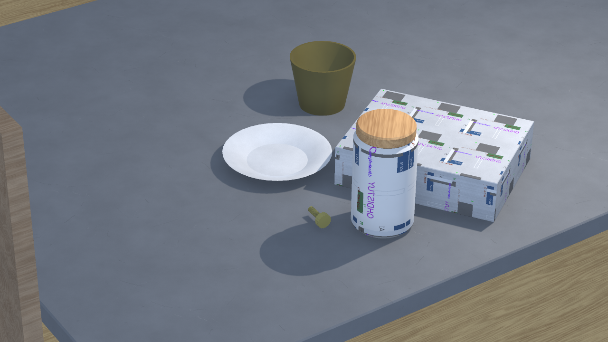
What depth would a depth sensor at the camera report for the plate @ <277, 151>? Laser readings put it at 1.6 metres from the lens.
1.6 metres.
